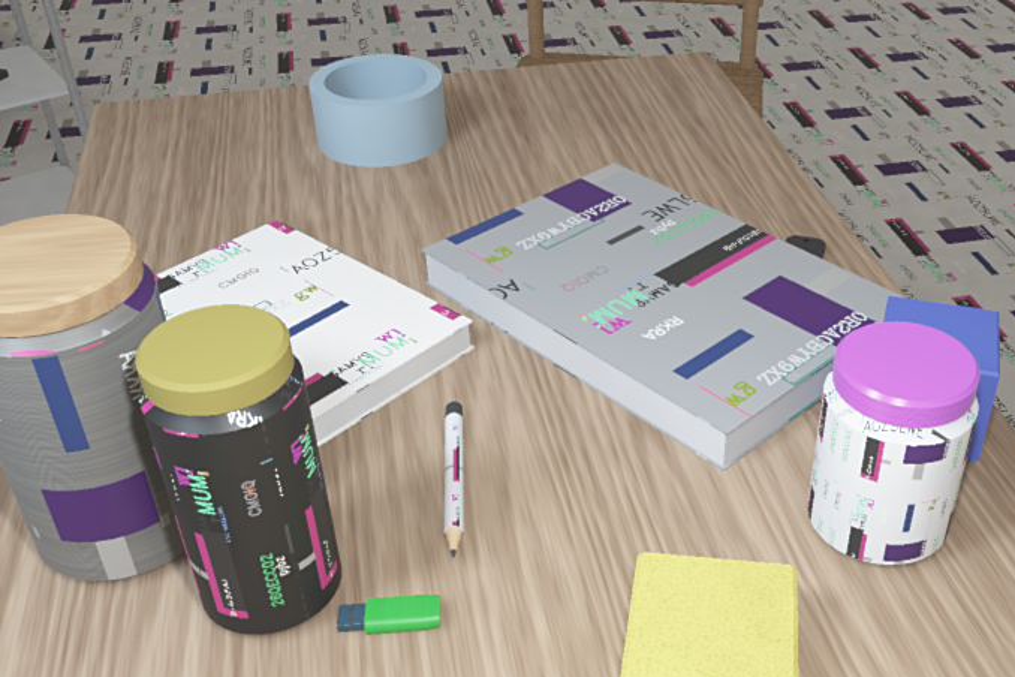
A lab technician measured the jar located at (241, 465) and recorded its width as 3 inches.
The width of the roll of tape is 4.9 inches.
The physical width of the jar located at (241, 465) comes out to 3 inches.
